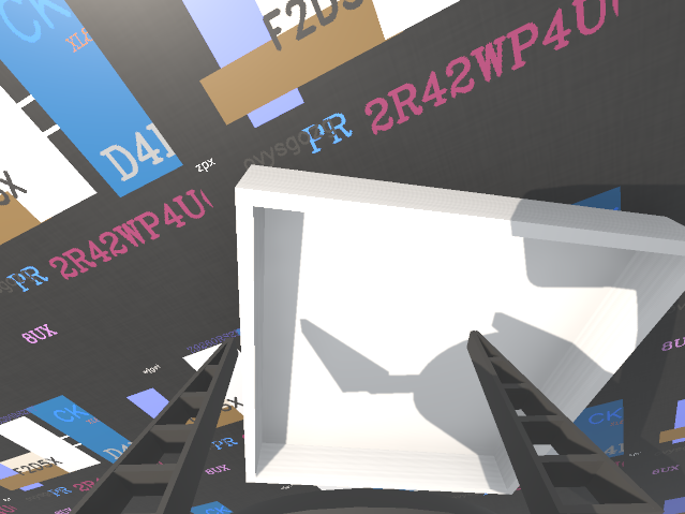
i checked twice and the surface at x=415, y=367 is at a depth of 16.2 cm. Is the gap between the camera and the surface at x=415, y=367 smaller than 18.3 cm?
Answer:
Yes
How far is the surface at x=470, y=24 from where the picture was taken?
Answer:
9.2 cm.
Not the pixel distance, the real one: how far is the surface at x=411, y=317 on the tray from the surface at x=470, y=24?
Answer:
It comes to 10.4 cm.
